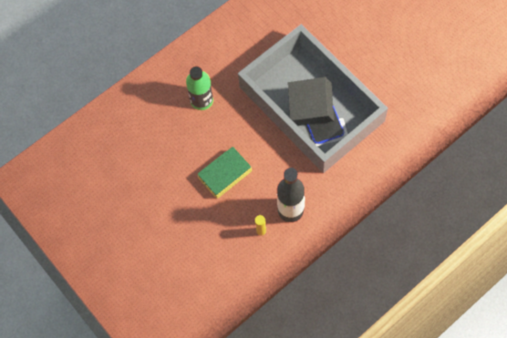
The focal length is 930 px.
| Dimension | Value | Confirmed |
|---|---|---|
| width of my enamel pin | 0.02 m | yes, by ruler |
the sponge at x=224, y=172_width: 0.07 m.
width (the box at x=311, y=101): 0.1 m.
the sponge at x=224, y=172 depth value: 2.13 m.
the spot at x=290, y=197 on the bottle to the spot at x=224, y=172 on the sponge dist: 0.22 m.
